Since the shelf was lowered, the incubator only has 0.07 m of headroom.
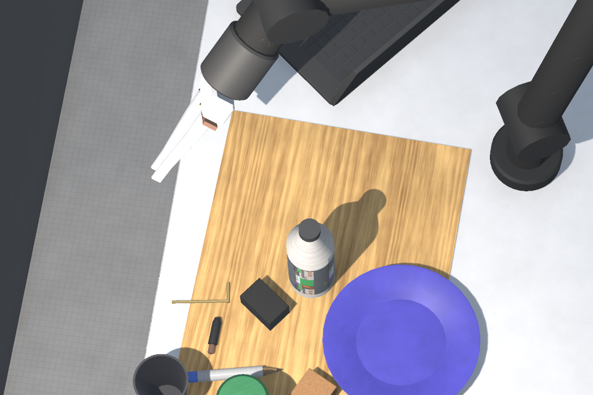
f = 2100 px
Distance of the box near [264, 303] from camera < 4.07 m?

yes

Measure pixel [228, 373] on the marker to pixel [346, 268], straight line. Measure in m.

0.23 m

